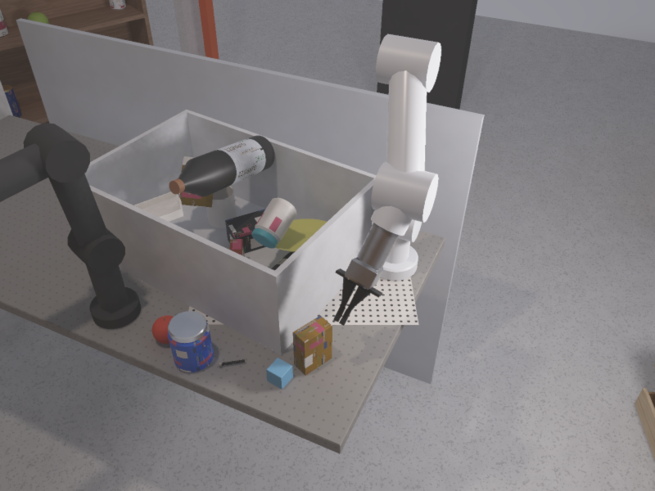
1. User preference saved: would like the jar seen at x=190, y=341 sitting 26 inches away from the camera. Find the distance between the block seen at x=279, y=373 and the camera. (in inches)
45 inches or so.
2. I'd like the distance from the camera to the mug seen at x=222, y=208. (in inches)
I'd estimate 59.4 inches.
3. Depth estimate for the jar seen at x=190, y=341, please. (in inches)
About 44.5 inches.
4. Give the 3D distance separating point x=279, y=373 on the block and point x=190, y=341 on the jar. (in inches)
That's roughly 7.2 inches.
